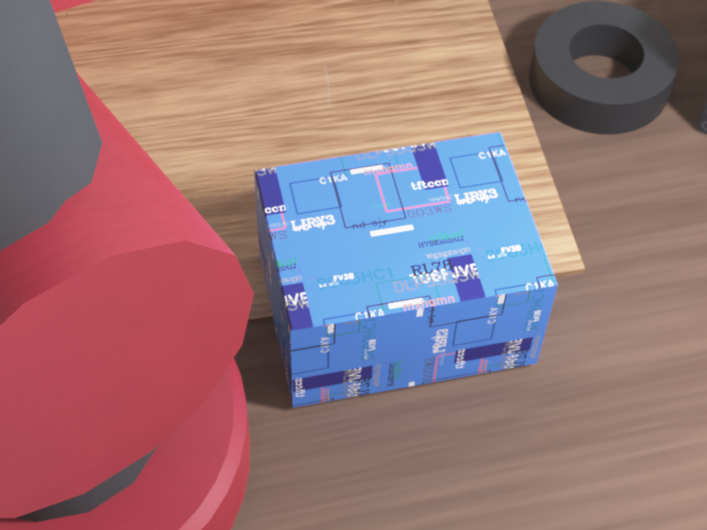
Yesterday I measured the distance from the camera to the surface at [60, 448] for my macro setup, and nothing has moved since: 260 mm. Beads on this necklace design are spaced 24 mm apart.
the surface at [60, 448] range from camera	260 mm
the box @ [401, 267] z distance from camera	341 mm
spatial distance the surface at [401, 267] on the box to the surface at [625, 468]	84 mm
